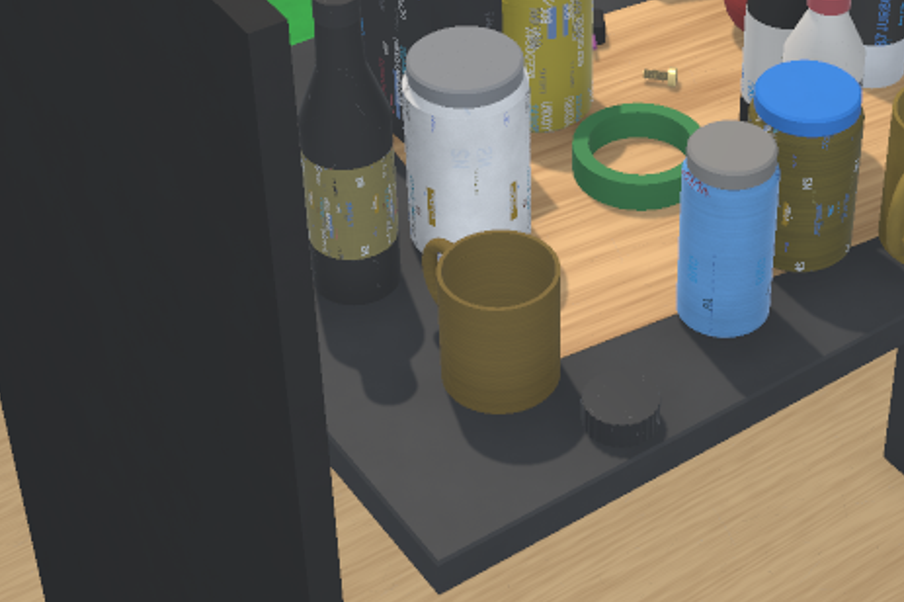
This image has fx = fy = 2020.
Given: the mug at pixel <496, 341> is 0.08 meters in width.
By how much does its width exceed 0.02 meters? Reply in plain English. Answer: Going by the figure you gave, it's 0.06 meters.
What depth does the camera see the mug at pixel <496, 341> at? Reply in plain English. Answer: Relative to the camera, the mug at pixel <496, 341> sits at a depth of 1.32 meters.
